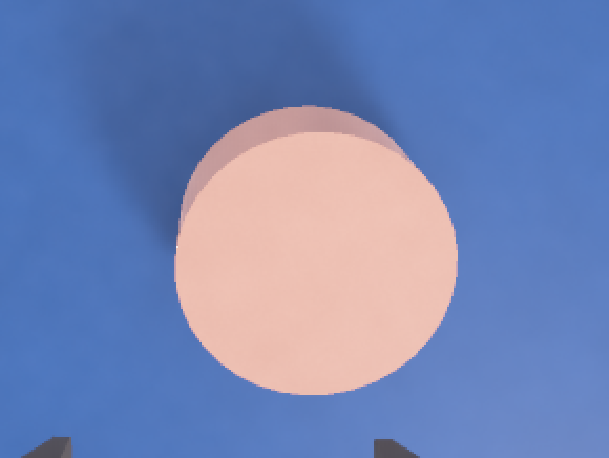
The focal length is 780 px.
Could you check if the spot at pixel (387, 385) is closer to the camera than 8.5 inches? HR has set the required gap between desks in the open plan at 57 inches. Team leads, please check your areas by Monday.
yes

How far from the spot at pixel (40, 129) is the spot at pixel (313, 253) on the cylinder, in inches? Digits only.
2.4

